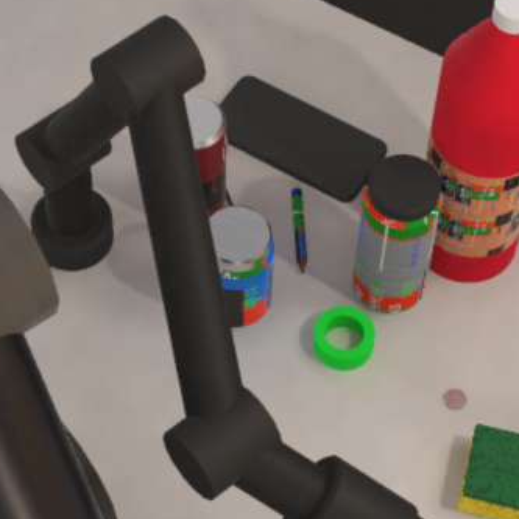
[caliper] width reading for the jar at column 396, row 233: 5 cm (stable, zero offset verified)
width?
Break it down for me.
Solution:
Real size ~ 5.0 cm (given)
Answer: 5.0 cm
